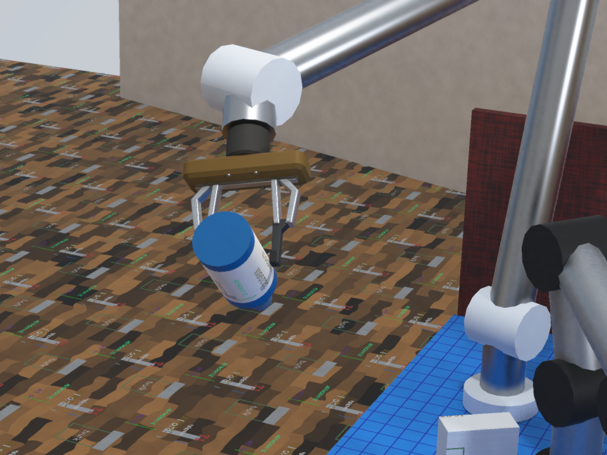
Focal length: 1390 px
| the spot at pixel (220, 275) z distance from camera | 156 centimeters |
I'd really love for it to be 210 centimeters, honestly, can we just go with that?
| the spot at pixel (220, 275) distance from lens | 156 centimeters |
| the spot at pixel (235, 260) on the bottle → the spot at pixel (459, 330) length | 92 centimeters |
